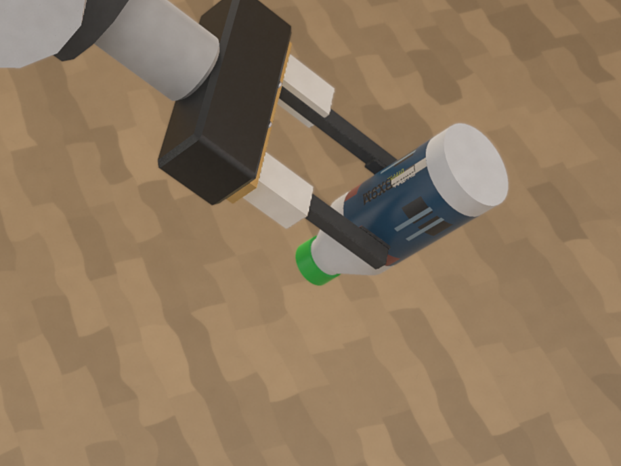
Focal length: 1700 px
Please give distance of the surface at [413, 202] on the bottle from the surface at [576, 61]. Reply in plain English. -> Somewhere around 82.6in.
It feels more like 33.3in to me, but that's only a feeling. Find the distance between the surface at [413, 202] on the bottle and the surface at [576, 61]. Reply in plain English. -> It comes to 82.6in.
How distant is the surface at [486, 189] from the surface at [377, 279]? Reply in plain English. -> Estimated: 64.9in.
